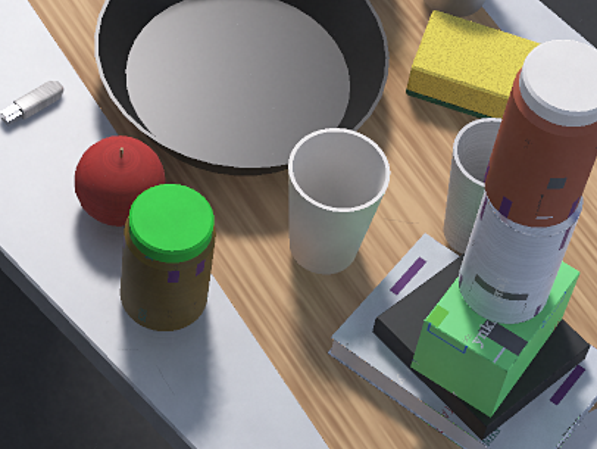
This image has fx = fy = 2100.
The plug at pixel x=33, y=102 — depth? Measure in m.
1.69 m
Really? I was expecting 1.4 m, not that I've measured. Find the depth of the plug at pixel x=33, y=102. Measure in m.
1.69 m
